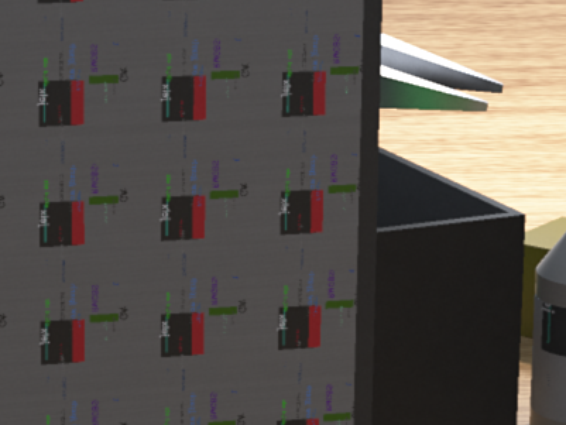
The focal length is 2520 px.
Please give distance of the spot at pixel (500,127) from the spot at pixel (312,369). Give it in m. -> Approximately 1.239m
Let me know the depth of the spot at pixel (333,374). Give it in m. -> Approximately 1.165m
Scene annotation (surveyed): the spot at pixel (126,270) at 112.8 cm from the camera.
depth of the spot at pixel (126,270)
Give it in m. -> 1.128m
